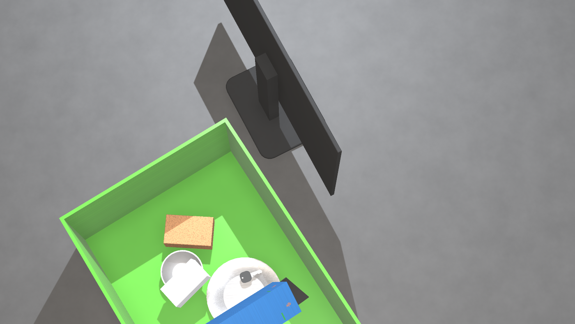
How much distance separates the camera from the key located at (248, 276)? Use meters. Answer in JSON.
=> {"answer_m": 2.17}
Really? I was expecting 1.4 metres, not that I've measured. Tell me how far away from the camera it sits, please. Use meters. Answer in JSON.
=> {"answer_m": 2.17}
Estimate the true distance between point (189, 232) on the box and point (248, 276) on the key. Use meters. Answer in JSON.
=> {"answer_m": 0.16}
